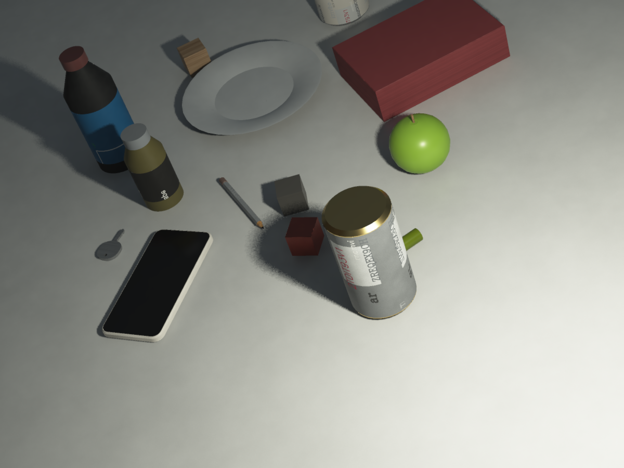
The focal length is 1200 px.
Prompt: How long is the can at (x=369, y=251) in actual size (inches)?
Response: Roughly 5.2 inches.

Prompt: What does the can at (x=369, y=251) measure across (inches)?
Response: Roughly 2.5 inches.

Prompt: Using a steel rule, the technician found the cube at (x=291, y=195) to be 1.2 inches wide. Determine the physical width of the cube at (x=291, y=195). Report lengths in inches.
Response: 1.2 inches.

